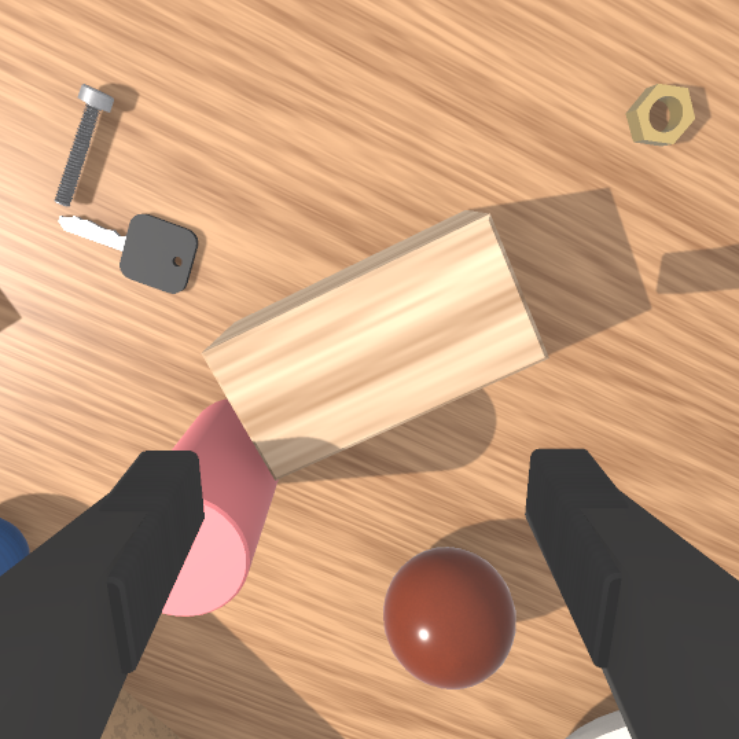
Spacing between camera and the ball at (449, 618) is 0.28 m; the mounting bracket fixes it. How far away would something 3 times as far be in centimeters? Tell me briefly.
It works out to 84cm.
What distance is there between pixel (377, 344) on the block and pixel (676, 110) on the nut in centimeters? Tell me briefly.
Straight line: 17.4cm.
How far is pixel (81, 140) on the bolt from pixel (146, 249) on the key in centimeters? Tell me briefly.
Straight line: 5.3cm.
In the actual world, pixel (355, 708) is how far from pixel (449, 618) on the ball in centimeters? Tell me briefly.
13.9cm
